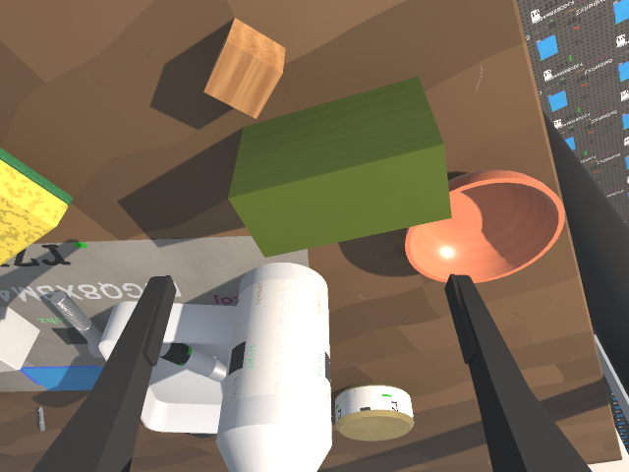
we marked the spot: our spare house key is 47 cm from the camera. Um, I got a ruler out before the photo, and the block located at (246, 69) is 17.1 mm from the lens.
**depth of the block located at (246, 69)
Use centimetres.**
17.1 mm can't be right. It looks like about 17.1 cm.

